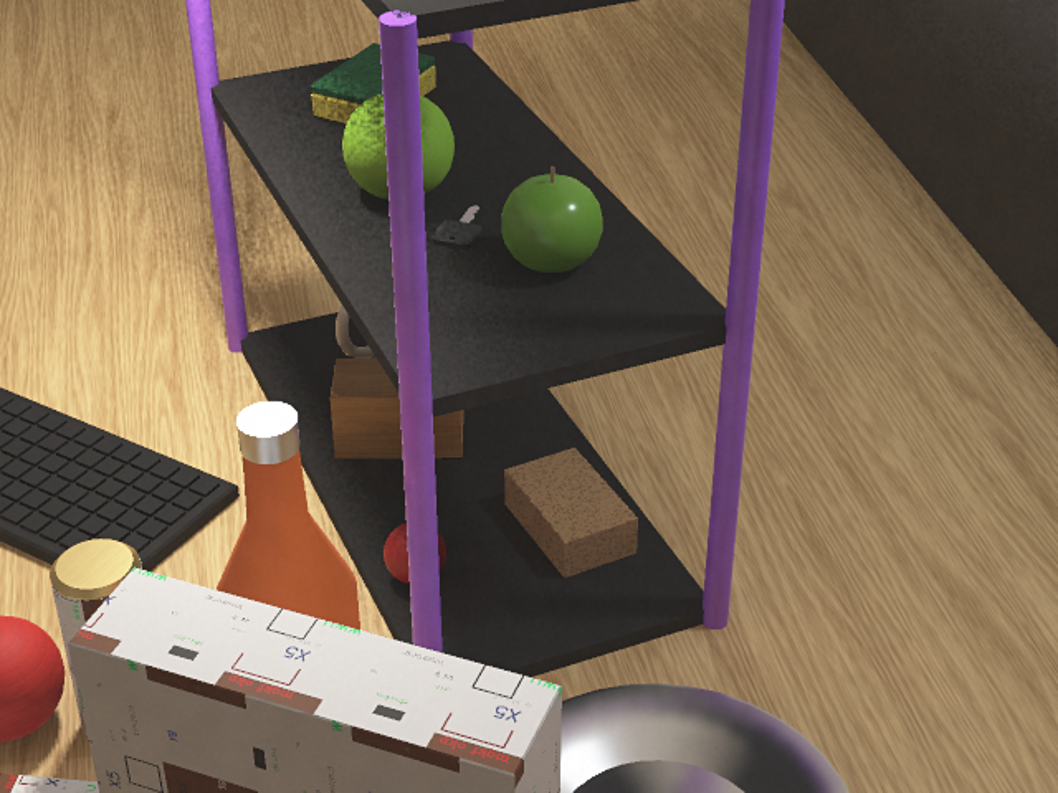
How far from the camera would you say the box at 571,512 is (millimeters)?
1191

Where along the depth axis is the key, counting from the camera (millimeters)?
1110

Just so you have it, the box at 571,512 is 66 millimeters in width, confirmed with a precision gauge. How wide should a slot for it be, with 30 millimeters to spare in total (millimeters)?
96

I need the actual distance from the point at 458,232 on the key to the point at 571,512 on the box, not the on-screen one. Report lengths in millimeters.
218

